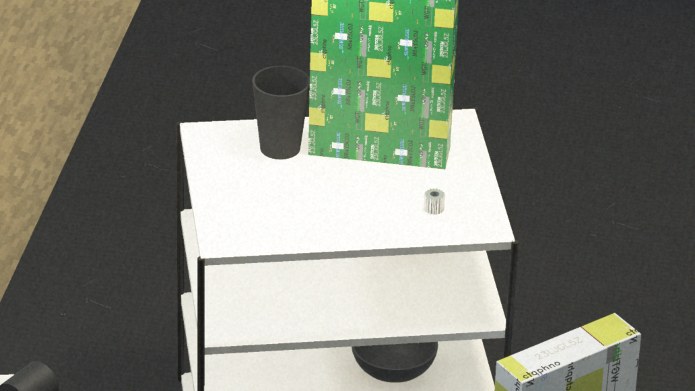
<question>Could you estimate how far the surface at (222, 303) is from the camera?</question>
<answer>The camera is 3.96m from the surface at (222, 303).</answer>
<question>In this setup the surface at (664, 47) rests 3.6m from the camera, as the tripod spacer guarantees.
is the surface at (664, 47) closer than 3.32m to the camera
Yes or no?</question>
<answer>no</answer>
